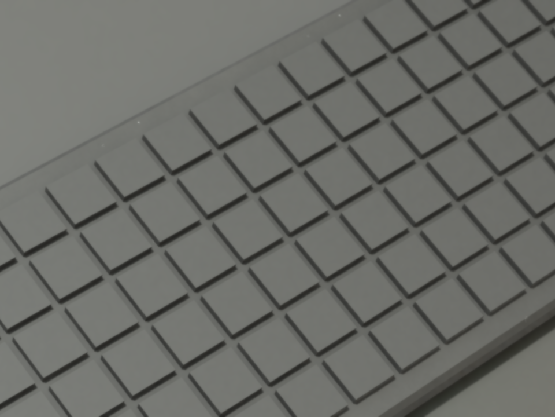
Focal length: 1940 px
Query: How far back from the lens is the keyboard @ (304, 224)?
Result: 620 mm
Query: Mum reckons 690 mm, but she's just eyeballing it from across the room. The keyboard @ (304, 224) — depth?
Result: 620 mm
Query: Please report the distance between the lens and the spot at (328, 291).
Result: 612 mm
